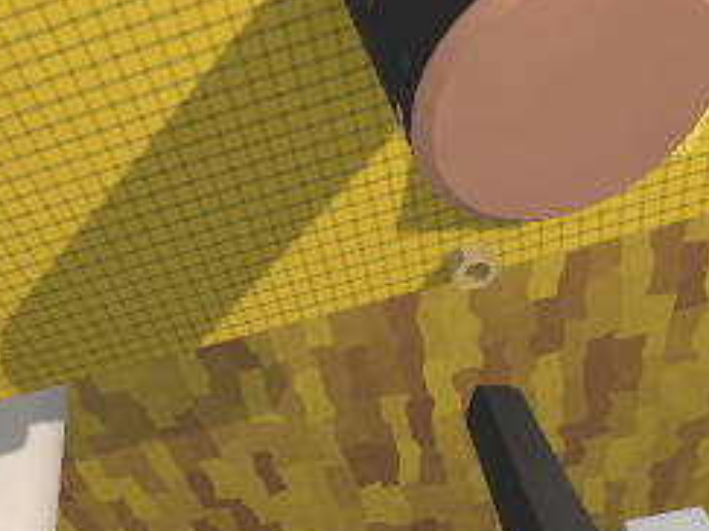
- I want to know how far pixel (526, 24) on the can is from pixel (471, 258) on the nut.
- Approximately 0.19 meters.
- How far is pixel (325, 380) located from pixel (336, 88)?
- The distance is about 1.14 meters.
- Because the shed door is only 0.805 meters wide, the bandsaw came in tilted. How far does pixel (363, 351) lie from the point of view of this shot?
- I'd estimate 1.384 meters.
